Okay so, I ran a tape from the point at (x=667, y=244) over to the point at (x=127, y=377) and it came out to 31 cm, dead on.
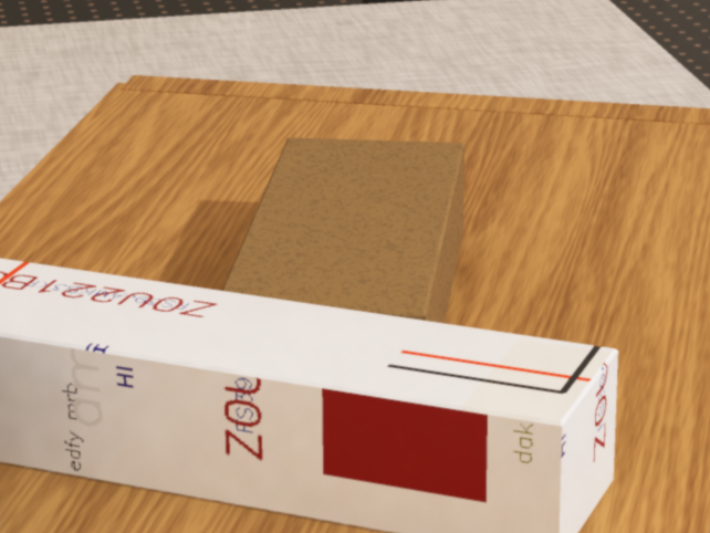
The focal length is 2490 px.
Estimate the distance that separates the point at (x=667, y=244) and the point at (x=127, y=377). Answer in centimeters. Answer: From what you told me, 31 cm.
